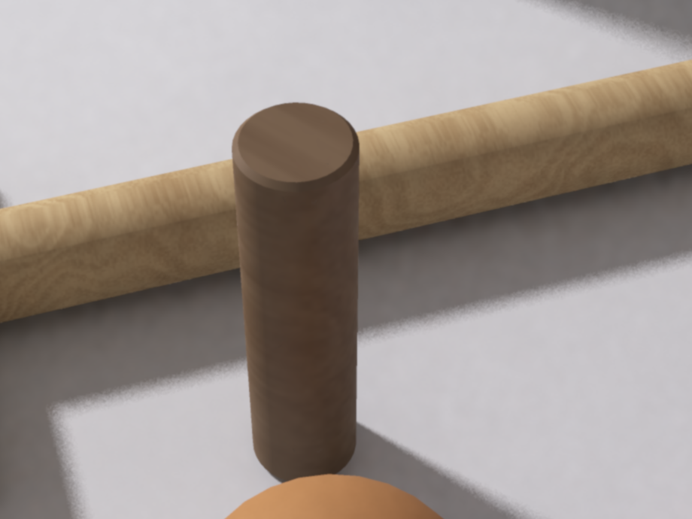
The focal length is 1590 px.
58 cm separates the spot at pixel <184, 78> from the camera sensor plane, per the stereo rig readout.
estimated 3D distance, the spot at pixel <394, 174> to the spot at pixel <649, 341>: 9.5 cm
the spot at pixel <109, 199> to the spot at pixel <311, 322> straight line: 11 cm
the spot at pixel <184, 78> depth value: 58 cm
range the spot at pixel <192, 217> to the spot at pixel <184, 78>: 10.6 cm
